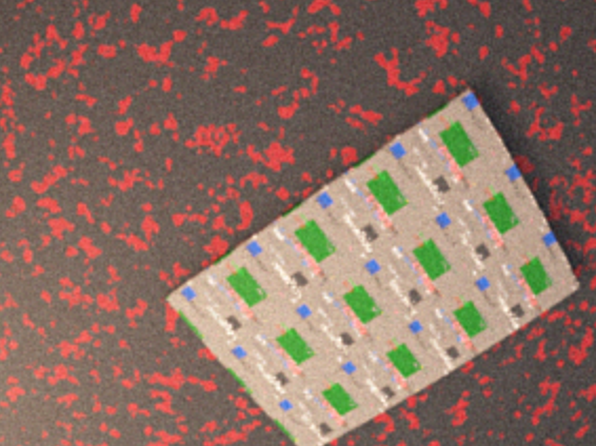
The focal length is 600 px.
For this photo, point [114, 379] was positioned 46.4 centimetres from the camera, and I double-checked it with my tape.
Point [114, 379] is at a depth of 46.4 centimetres.
